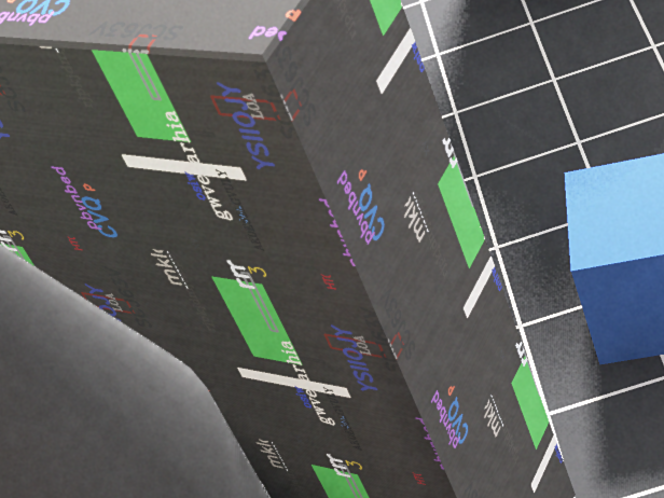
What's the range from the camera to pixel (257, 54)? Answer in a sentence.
The range from the camera to pixel (257, 54) is 0.237 m.
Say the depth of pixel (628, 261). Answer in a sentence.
Pixel (628, 261) has a depth from the camera of 0.361 m.
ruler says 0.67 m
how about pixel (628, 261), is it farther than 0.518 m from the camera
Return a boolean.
True
